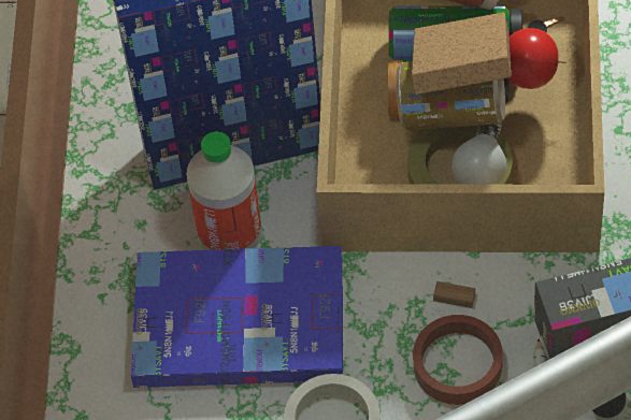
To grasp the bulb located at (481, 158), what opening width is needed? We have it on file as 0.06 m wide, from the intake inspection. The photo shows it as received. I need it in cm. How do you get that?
Physical span ~ 6.0 cm (as stated)
There's nothing to calculate: the width is 6.0 cm.
